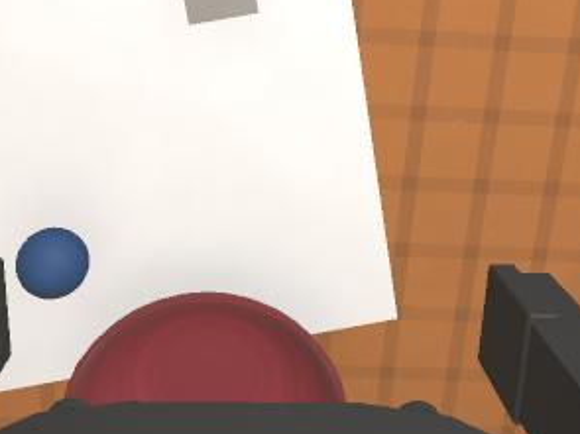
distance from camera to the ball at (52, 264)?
It's roughly 0.367 m from the lens.
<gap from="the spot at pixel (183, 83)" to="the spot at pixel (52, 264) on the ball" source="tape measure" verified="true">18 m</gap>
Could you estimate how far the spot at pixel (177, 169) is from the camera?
Estimated at 0.392 m.
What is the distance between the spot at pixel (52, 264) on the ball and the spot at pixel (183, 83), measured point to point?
That 18 m doesn't fit this picture. I'd estimate 0.13 m.
